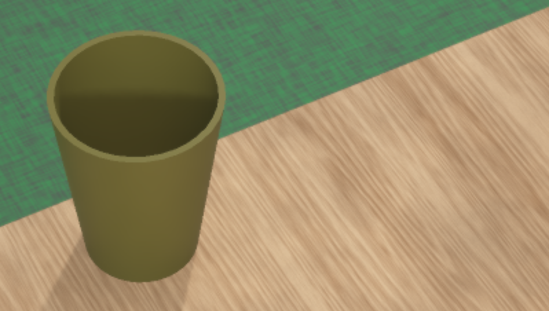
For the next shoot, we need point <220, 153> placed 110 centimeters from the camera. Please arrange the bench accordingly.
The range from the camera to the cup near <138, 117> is 83.1 centimeters.
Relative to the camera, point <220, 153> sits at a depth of 88.6 centimeters.
